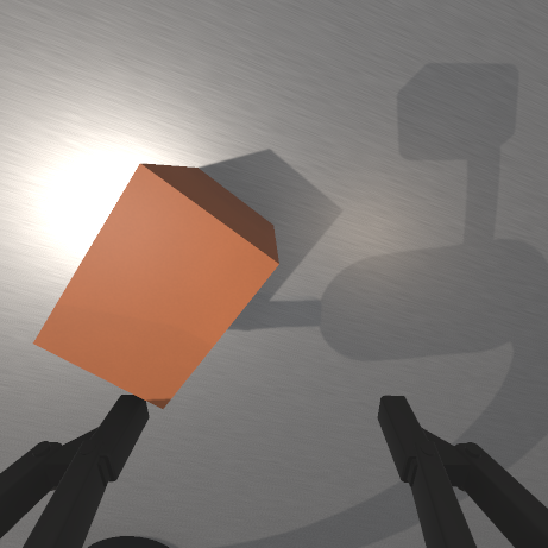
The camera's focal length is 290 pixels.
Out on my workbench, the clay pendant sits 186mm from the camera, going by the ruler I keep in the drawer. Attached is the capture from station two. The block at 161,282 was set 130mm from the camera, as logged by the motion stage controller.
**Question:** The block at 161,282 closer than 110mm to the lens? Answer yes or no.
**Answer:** no

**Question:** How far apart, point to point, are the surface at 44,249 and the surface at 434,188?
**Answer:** 303mm

